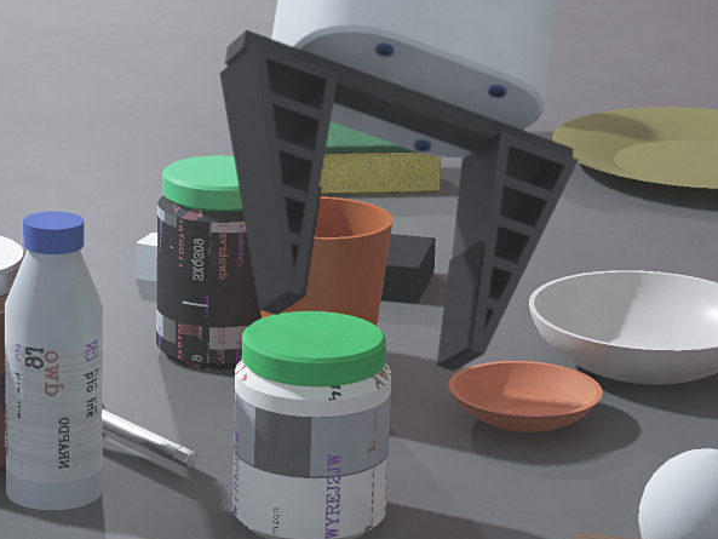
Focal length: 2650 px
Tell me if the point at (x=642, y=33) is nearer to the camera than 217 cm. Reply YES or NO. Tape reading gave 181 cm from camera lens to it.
YES
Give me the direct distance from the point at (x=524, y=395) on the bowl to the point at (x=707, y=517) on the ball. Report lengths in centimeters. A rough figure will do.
21 cm
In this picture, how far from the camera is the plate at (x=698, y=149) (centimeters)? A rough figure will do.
152 cm
